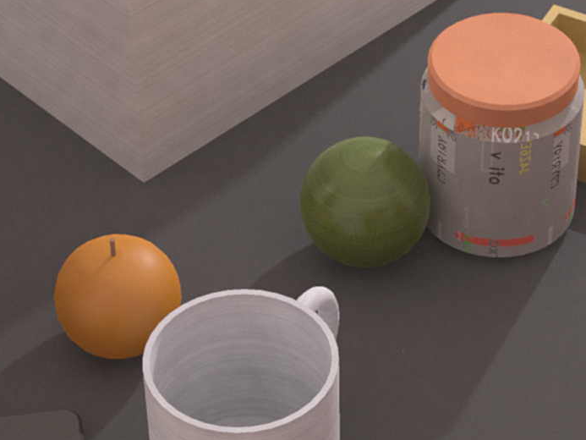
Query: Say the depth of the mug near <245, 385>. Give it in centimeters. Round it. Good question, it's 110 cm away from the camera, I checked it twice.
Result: 110 cm
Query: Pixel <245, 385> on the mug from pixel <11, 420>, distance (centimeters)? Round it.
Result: ~12 cm
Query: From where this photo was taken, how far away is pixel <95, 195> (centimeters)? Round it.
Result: ~124 cm
